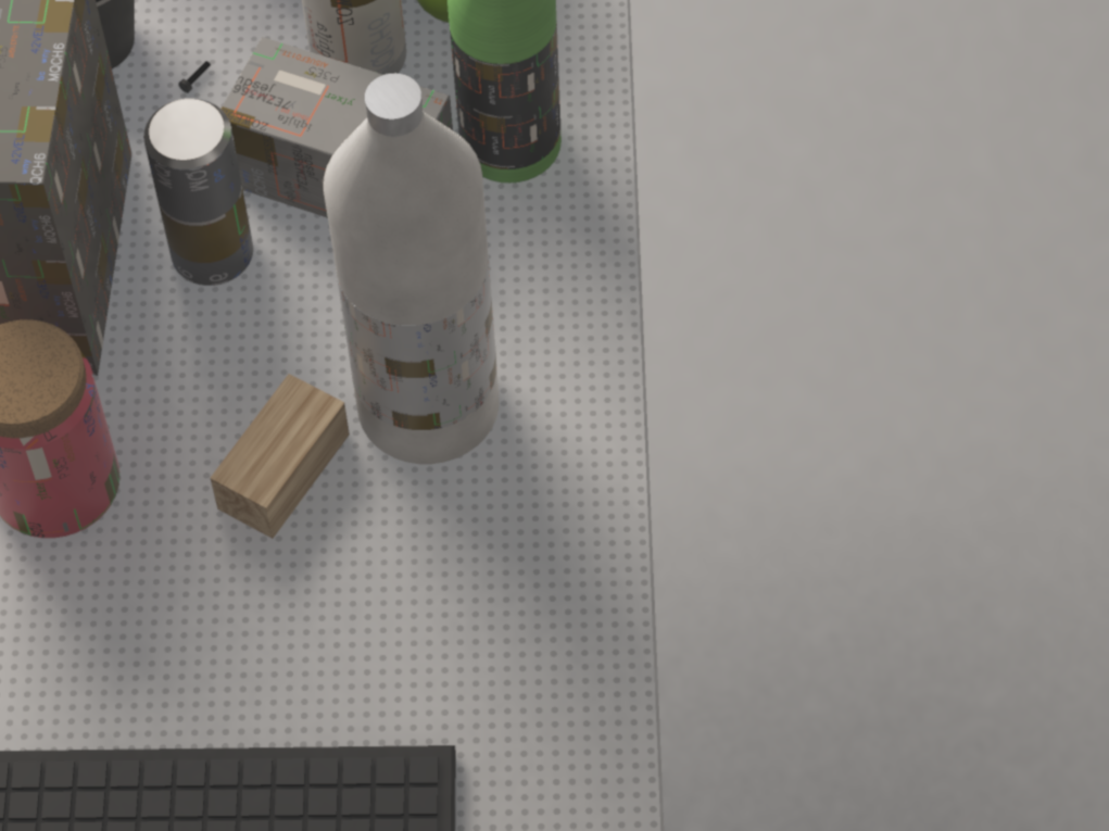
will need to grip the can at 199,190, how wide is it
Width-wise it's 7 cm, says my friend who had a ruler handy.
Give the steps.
Physical size = 7.0 cm (given)
No estimate is needed, so the answer is 7.0 cm.
